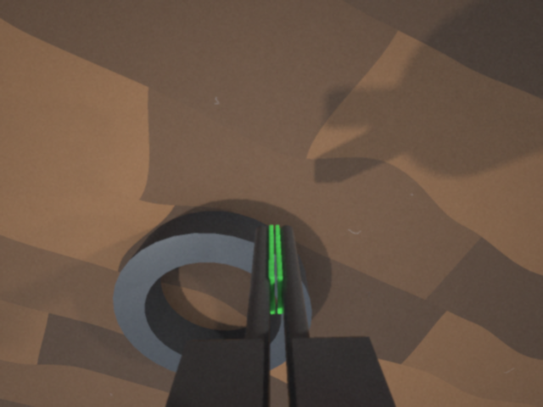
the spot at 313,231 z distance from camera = 157 millimeters
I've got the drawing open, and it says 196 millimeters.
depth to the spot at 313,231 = 196 millimeters
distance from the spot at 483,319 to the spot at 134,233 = 289 millimeters
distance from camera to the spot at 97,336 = 242 millimeters
